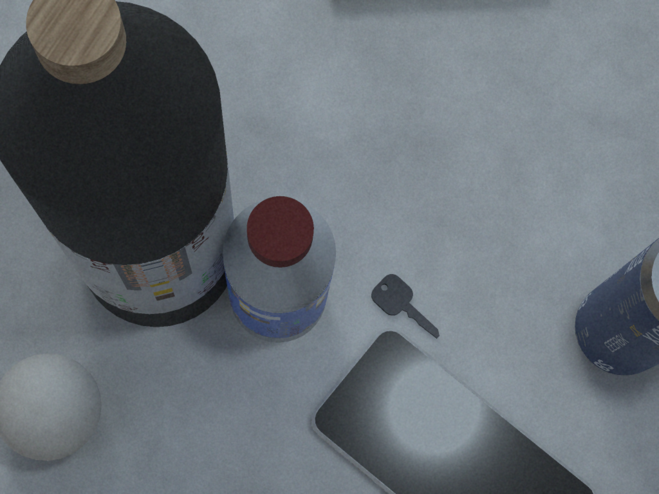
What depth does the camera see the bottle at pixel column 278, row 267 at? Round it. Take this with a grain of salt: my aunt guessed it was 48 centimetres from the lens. 56 centimetres
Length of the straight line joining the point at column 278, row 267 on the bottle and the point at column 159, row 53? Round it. 15 centimetres
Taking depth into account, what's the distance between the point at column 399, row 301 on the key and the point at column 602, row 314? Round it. 12 centimetres
